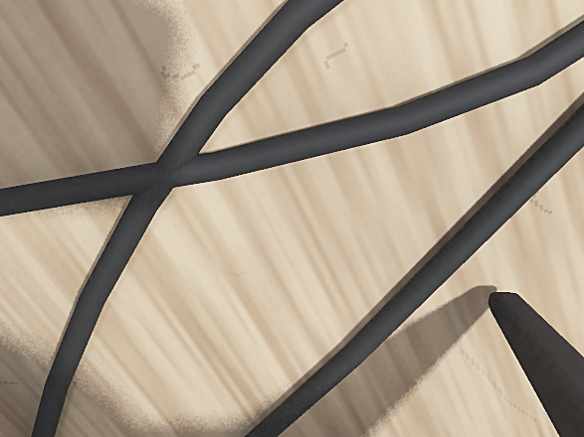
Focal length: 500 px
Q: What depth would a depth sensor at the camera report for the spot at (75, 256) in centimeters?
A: The distance between the lens and the spot at (75, 256) is 9.7 cm.
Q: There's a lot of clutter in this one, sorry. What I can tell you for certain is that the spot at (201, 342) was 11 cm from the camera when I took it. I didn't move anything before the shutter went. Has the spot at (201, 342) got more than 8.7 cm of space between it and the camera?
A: yes
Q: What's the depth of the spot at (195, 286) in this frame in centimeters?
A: The camera sees the spot at (195, 286) at a depth of 10.3 cm.
